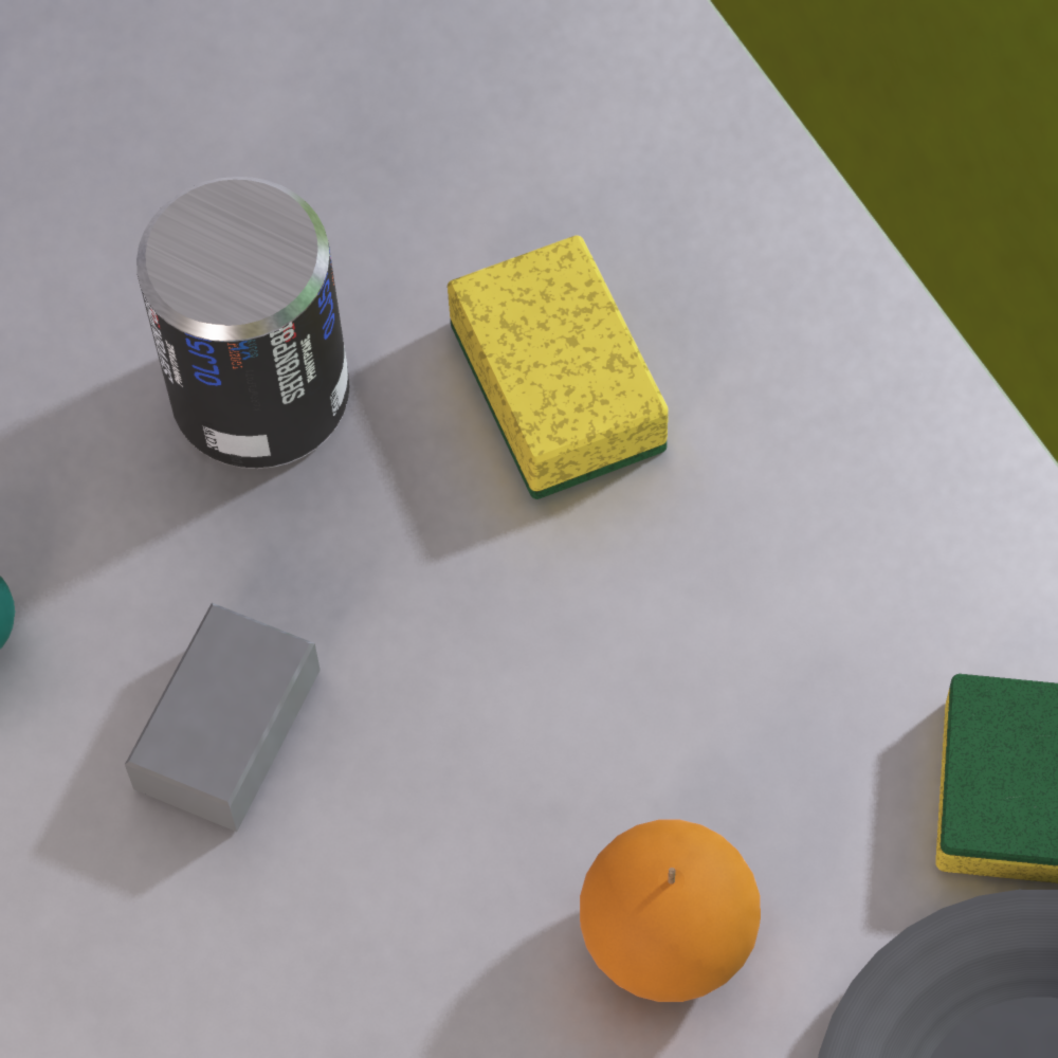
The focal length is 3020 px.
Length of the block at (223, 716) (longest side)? around 0.078 m
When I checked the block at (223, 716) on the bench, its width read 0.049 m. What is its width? 0.049 m
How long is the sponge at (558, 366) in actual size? around 0.097 m
